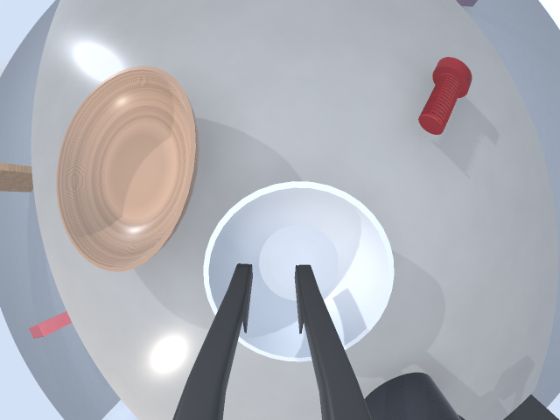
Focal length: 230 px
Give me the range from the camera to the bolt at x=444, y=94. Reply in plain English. The z-distance from the camera to the bolt at x=444, y=94 is 11 cm.
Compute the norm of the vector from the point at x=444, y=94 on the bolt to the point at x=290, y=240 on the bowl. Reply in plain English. Straight-line distance, the point at x=444, y=94 on the bolt to the point at x=290, y=240 on the bowl: 15 cm.
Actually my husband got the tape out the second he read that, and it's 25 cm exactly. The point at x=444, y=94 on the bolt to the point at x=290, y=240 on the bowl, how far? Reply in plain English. A string stretched from the point at x=444, y=94 on the bolt to the point at x=290, y=240 on the bowl would measure 25 cm.
